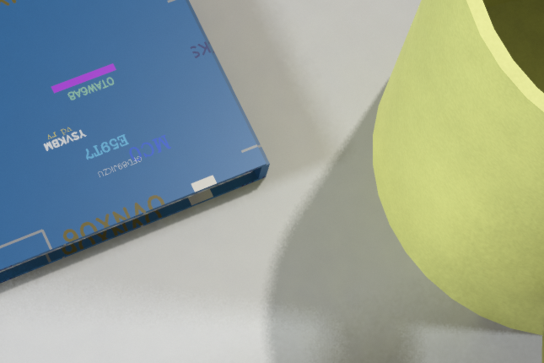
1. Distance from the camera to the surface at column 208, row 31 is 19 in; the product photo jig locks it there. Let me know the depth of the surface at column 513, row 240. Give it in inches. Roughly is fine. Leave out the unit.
17
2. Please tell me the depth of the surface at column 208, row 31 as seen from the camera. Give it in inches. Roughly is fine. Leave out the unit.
19
